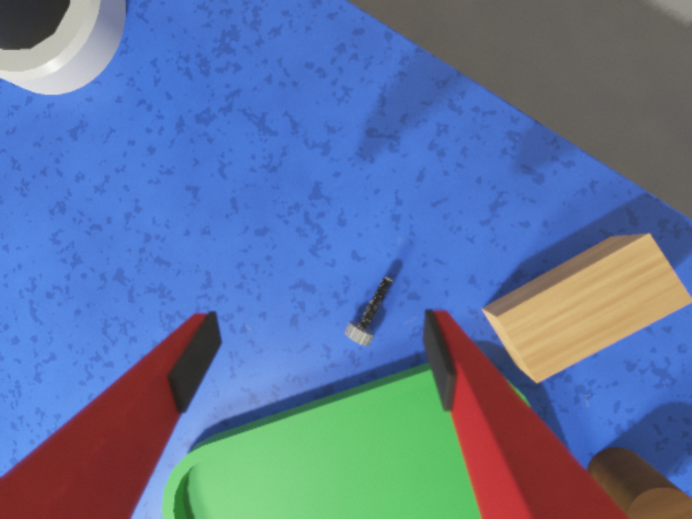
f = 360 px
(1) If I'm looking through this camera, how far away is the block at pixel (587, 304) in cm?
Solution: About 14.8 centimeters.
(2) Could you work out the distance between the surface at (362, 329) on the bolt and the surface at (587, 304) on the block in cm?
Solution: About 9.7 centimeters.
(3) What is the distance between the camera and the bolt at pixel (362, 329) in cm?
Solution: About 17.6 centimeters.
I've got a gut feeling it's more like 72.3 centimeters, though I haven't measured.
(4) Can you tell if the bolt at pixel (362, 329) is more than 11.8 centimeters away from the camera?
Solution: Yes.
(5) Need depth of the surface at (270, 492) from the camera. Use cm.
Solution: About 19 centimeters.
